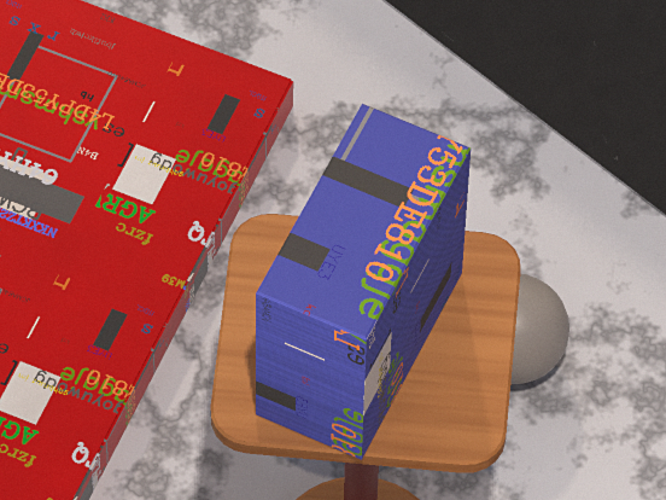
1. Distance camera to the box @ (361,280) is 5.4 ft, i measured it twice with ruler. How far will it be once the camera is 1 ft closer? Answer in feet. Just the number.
4.4
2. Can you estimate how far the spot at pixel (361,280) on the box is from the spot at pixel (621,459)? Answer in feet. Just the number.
0.9
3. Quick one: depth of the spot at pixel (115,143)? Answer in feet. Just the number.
6.4
